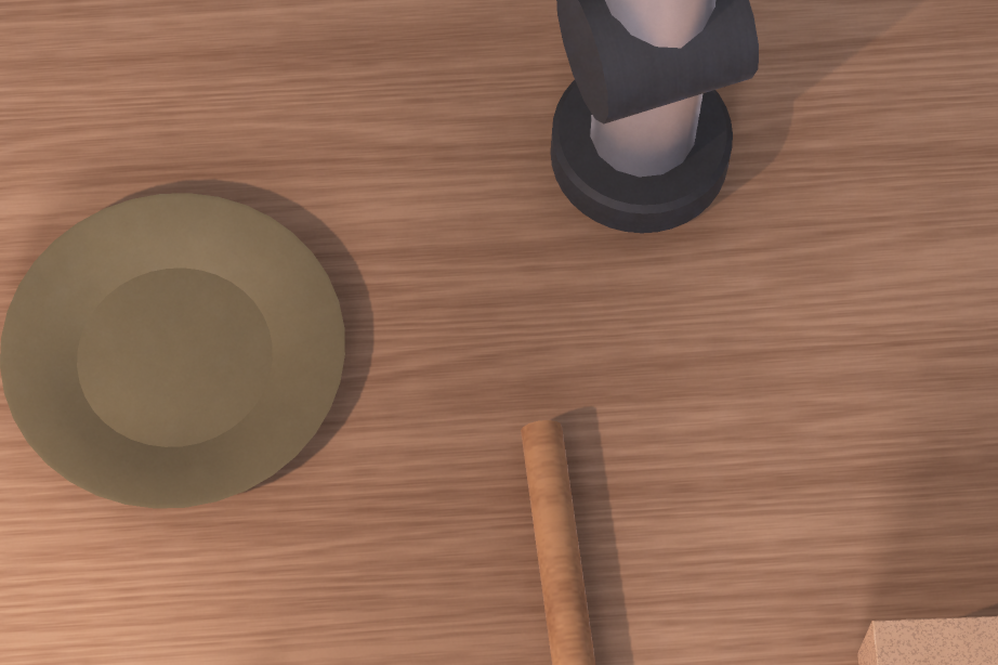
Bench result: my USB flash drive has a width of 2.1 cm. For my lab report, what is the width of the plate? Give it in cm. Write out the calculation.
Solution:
Distance ≈ 167.8 cm
Edge pixels: (0, 357), (345, 344)
Span in pixels = √((345 - 0)² + (357 - 344)²) = 345 px
Focal length ≈ 2760 px
Real span = distance × span in pixels / focal length = 167.8 × 345 / 2760 = 21.0 cm
